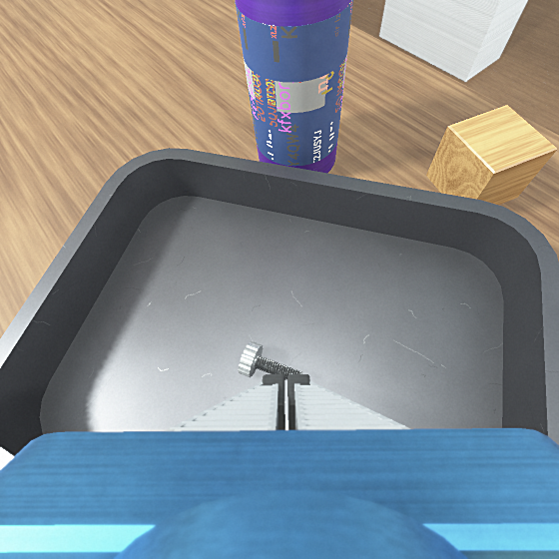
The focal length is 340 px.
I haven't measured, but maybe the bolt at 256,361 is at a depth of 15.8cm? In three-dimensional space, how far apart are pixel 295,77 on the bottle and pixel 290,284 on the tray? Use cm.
around 9.1cm
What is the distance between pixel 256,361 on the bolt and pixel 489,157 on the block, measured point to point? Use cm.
around 14cm
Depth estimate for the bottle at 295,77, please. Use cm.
around 14.4cm
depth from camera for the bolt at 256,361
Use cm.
around 14.2cm
